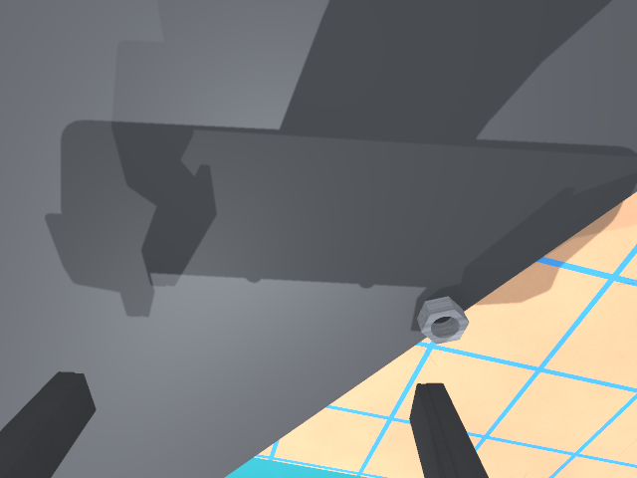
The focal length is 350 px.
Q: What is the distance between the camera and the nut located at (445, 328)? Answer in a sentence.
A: The camera sees the nut located at (445, 328) at a depth of 11.4 cm.
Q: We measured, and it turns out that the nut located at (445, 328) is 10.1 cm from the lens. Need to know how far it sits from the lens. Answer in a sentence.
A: The camera sees the nut located at (445, 328) at a depth of 10.1 cm.
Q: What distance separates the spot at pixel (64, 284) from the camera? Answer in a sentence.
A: The spot at pixel (64, 284) is at a depth of 10.1 cm.
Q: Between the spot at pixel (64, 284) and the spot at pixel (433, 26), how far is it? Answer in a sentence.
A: Going straight from the spot at pixel (433, 26) to the spot at pixel (64, 284) covers 11.5 cm.
